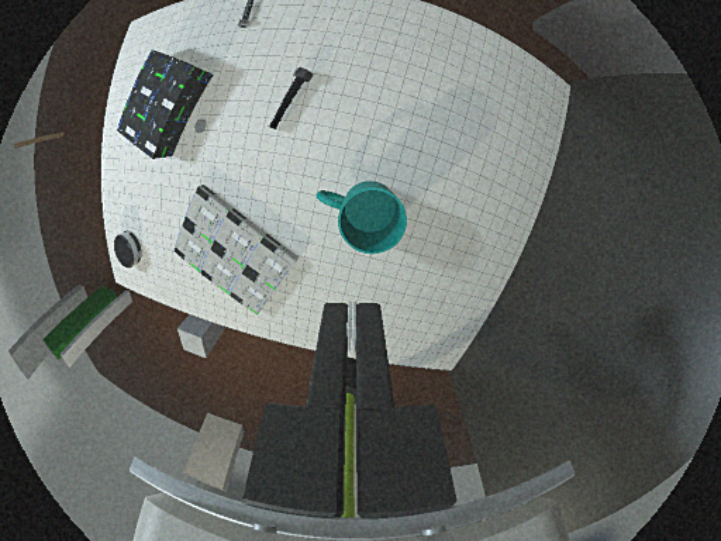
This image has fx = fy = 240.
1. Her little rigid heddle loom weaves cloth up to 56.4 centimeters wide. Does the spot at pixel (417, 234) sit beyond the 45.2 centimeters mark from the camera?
no
